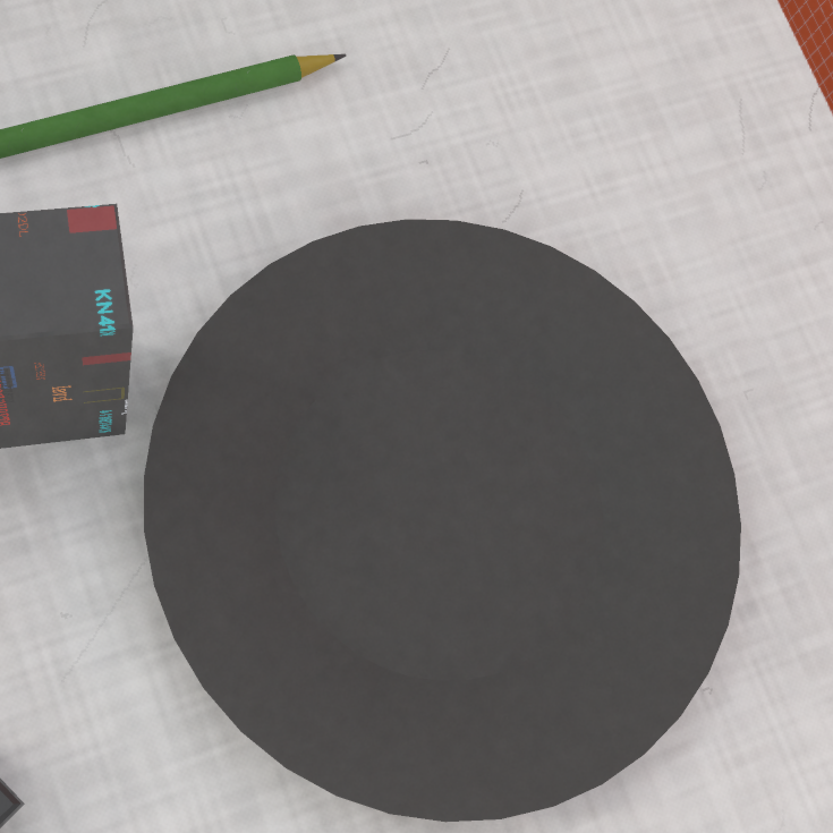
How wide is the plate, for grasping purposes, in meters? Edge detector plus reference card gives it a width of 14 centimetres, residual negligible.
0.14 metres
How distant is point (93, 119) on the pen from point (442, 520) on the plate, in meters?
0.129 metres
